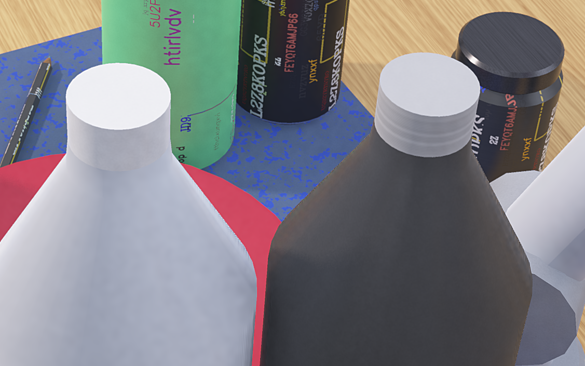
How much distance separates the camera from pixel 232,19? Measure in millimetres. 836 mm.
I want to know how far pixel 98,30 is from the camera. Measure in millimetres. 985 mm.
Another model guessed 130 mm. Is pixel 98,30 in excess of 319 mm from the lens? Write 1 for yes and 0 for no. 1
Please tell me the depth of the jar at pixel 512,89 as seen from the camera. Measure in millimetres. 834 mm.
